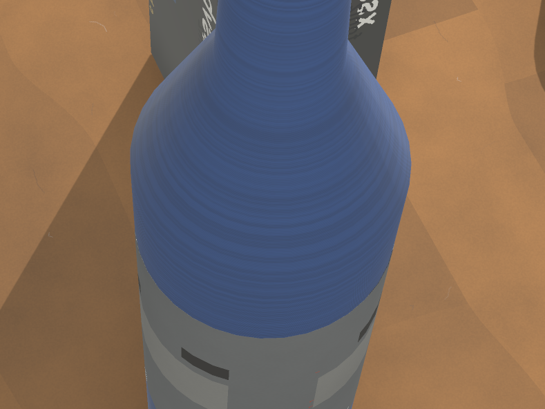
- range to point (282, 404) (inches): 18.7
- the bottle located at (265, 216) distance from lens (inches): 15
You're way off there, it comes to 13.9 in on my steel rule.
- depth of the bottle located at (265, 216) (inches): 13.9
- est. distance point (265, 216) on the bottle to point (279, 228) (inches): 0.2
